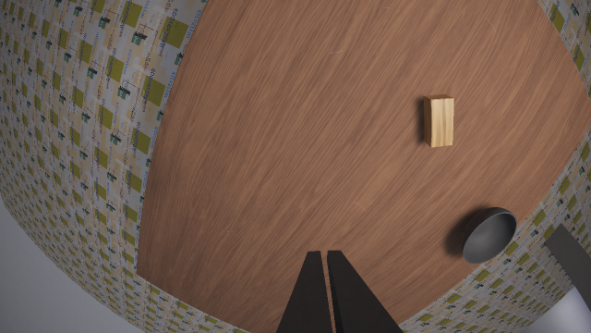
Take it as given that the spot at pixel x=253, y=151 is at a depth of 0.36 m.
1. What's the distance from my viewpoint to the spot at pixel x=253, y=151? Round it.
0.36 m
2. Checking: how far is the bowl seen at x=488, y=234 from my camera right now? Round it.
Approx. 0.37 m
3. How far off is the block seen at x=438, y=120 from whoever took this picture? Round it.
Approx. 0.28 m
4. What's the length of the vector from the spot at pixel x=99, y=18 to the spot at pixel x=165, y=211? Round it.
Approx. 1.41 m
